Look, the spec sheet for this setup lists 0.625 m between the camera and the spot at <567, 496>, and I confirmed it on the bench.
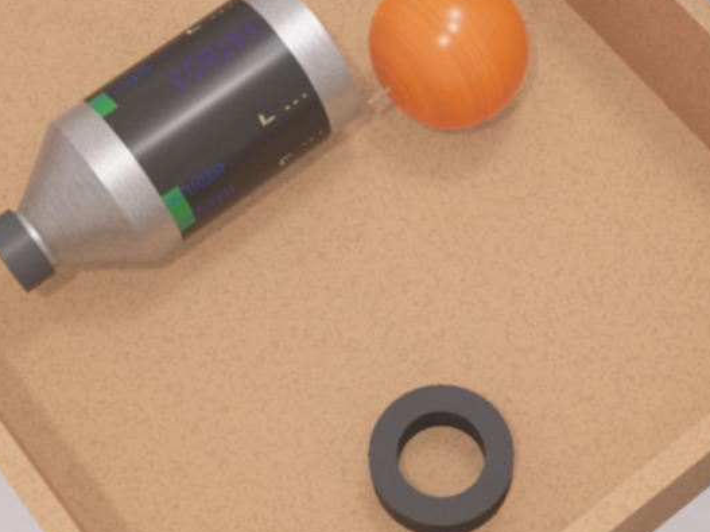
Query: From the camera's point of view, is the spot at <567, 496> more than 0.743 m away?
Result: No
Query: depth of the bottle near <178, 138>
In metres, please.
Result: 0.621
